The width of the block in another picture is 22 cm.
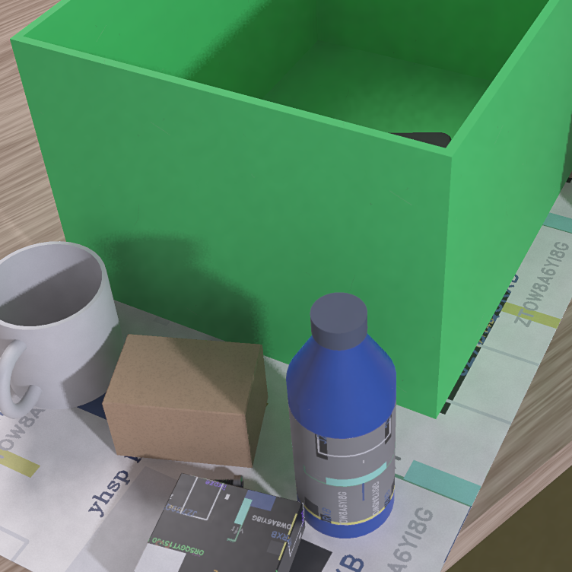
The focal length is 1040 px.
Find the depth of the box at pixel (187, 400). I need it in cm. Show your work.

Physical size ≈ 10.4 cm
Endpoints: (107, 392), (265, 407)
Apparent size = √((265 - 107)² + (407 - 392)²) = 159 px
Depth = focal length · physical size / apparent size = 1040 · 10.4 / 159 = 68.0 cm
